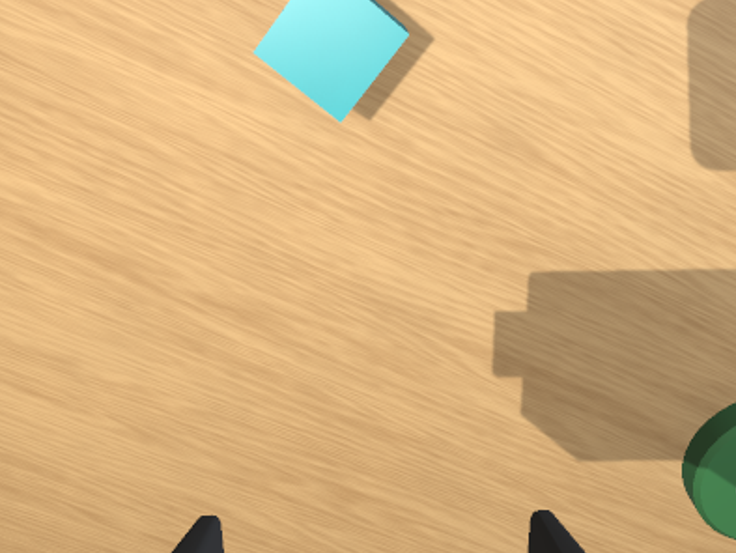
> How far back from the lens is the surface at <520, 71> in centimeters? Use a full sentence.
In camera coordinates, the surface at <520, 71> has a depth of 36 cm.
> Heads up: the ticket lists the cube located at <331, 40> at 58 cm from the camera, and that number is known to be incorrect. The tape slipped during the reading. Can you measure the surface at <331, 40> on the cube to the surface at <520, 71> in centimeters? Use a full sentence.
Taking depth into account, the surface at <331, 40> on the cube and the surface at <520, 71> are 10 cm apart.
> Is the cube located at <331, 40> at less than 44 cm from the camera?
yes
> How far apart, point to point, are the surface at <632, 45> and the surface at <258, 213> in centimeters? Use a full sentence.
The segment joining the surface at <632, 45> and the surface at <258, 213> has a length of 19 cm.
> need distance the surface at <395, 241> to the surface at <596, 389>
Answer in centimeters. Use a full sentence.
In the real scene, the surface at <395, 241> and the surface at <596, 389> are separated by 14 cm, point to point.
